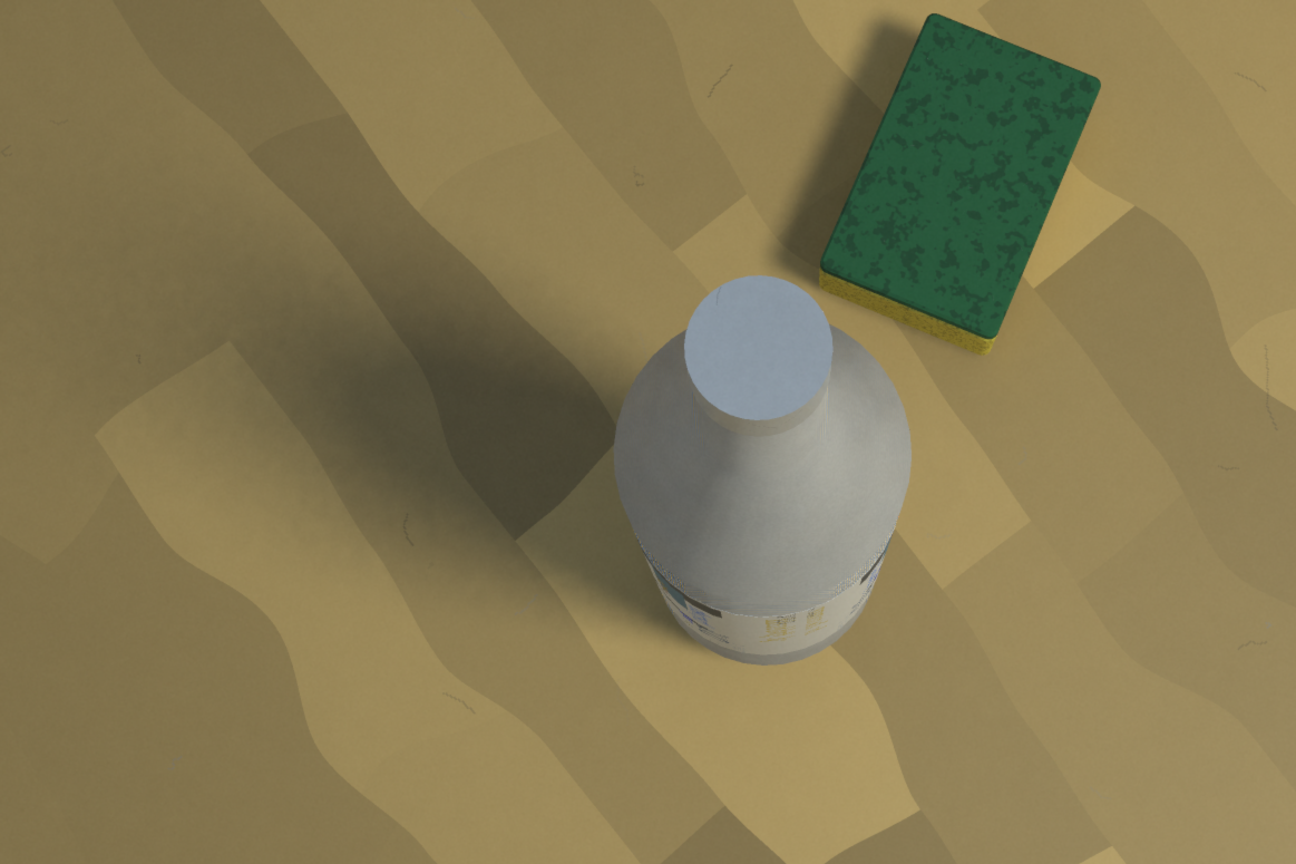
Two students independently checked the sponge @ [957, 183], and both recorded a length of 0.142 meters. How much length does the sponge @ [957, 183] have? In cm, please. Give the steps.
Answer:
Real size ≈ 14.2 cm (given)
Answer: 14.2 cm
